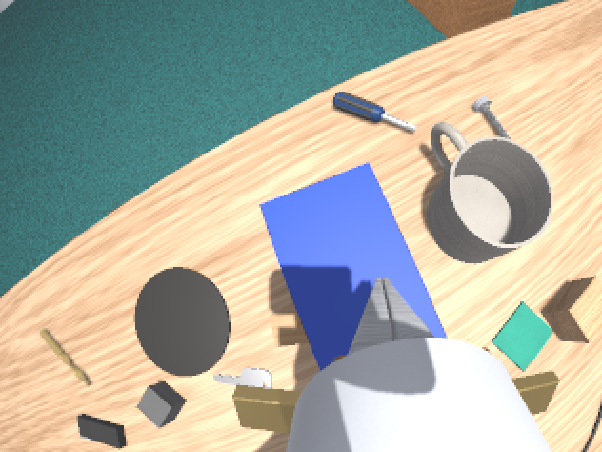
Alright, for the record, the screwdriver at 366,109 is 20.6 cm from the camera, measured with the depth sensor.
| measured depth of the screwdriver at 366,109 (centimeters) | 20.6 |
